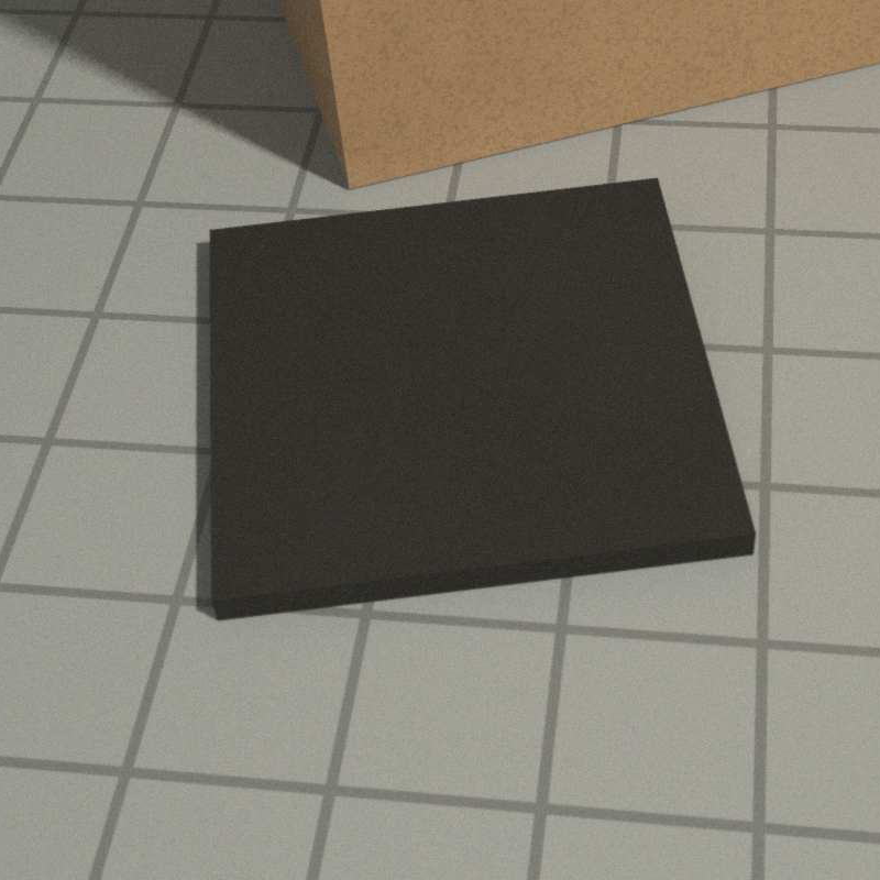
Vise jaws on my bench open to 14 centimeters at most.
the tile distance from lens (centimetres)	34.6
